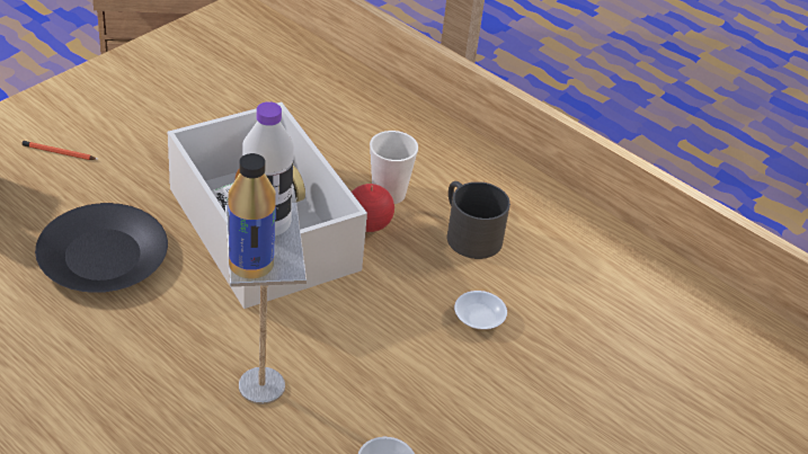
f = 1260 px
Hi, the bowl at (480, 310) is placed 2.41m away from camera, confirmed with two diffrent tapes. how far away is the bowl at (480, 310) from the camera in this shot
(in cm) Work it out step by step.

Depth ≈ 241.0 cm (given)
No estimate is needed, so the answer is 241.0 cm.
